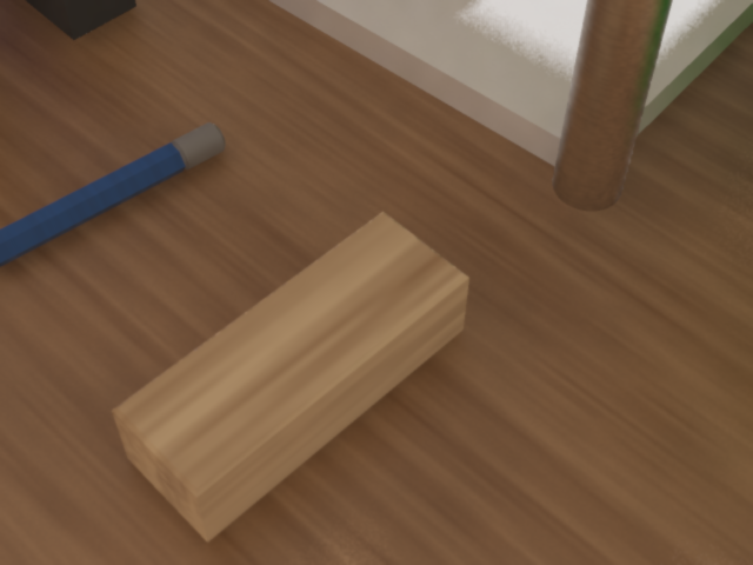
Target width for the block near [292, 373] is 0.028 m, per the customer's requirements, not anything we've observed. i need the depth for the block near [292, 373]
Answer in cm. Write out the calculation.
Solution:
Real size ≈ 3.3 cm
Opposite edges: (249, 309), (346, 426)
Size in the image = √((346 − 249)² + (426 − 309)²) = 152 px
Focal length ≈ 1130 px
Distance from the camera = focal length × real size ÷ size in the image = 1130 × 3.3 ÷ 152 = 24.5 cm
